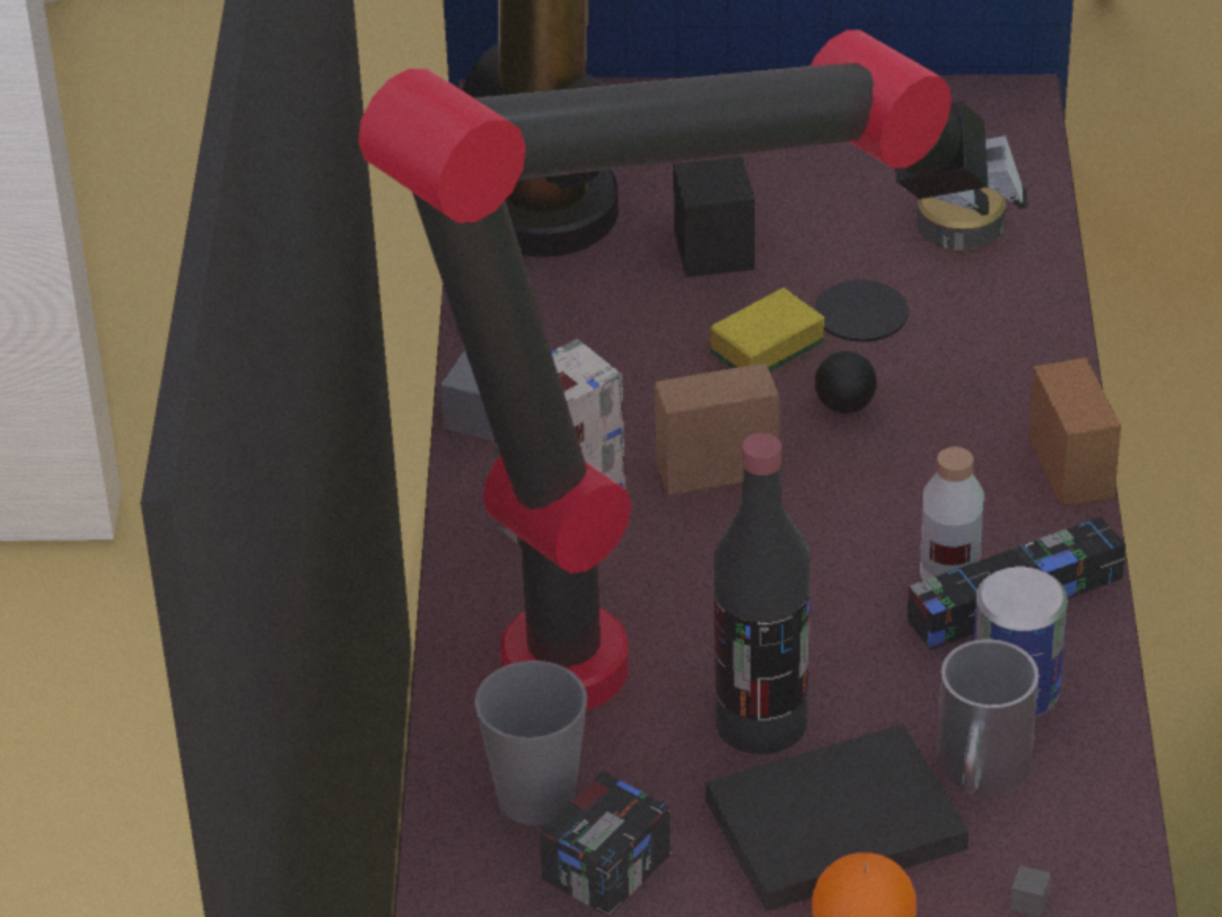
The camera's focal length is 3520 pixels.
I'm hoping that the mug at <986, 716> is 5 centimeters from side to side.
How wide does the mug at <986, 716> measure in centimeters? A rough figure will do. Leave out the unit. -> 8
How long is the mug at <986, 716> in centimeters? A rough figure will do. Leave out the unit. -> 12
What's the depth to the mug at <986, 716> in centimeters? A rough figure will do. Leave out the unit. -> 279
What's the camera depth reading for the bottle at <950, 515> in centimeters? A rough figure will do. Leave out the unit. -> 296
